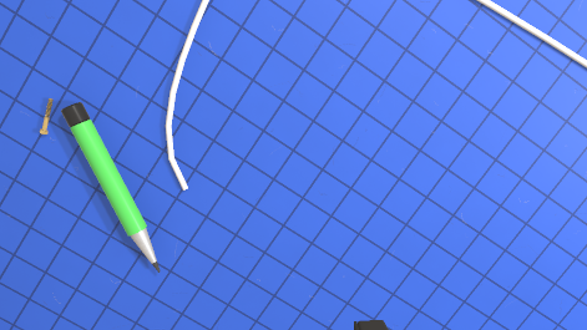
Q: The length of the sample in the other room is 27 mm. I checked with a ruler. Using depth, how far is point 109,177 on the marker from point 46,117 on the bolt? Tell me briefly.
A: Approximately 58 mm.
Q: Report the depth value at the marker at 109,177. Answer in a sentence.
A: I'd say 329 mm.
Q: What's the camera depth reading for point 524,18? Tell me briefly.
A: About 329 mm.
